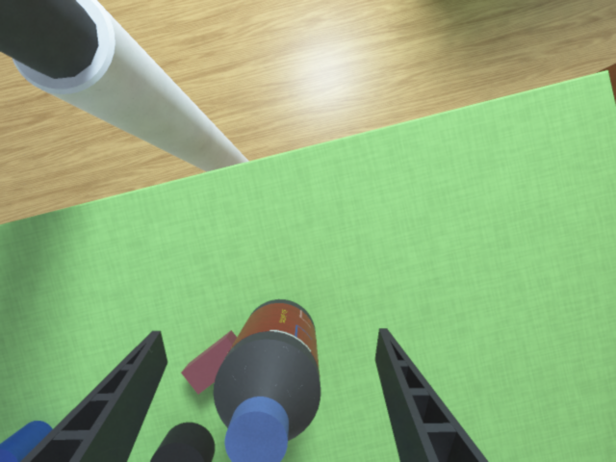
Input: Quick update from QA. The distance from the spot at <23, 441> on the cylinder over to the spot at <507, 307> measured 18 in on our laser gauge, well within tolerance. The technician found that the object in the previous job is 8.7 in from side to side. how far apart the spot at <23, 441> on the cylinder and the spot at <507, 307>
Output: 18 in.
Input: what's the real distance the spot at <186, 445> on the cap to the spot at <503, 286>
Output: 12.8 in.
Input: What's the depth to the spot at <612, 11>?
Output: 48.3 in.
